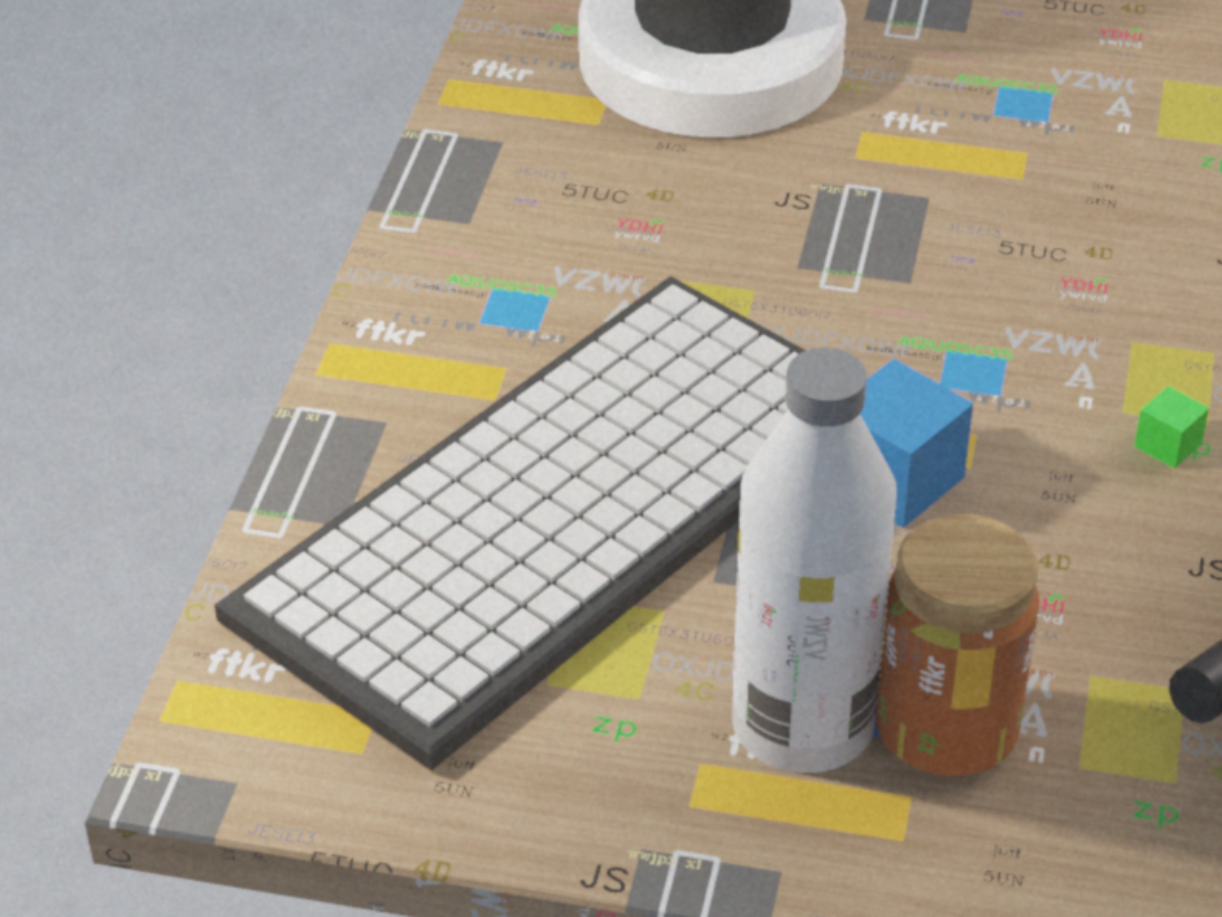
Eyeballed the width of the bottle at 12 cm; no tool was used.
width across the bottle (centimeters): 6
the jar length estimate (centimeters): 11
